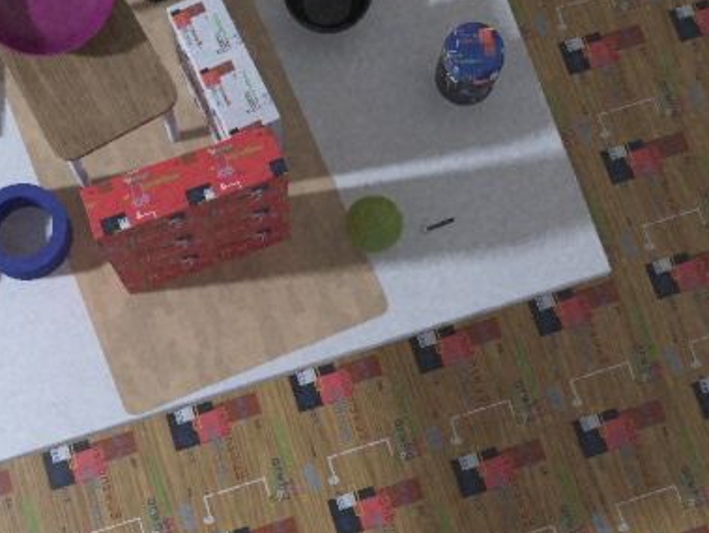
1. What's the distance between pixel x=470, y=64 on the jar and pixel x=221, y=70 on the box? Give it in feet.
About 1 foot
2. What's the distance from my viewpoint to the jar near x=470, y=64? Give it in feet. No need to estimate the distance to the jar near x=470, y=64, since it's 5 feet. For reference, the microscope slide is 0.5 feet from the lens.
5 feet
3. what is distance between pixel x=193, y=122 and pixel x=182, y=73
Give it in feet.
About 0.2 feet
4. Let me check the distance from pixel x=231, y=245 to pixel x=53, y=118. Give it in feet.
About 0.8 feet
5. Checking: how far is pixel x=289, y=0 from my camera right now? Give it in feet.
About 5.3 feet
